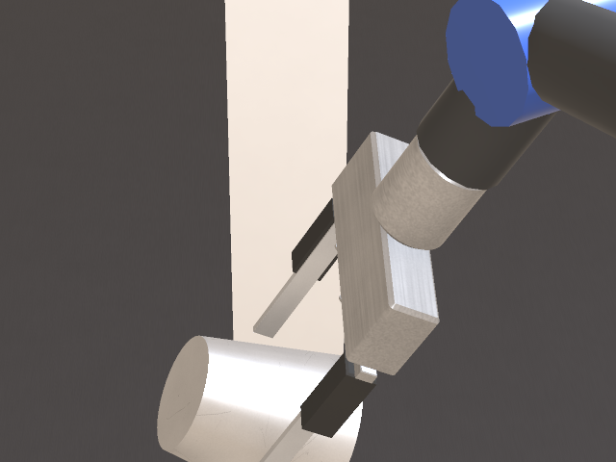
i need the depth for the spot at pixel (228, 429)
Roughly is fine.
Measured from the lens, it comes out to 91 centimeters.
91 centimeters
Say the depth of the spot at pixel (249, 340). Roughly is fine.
160 centimeters
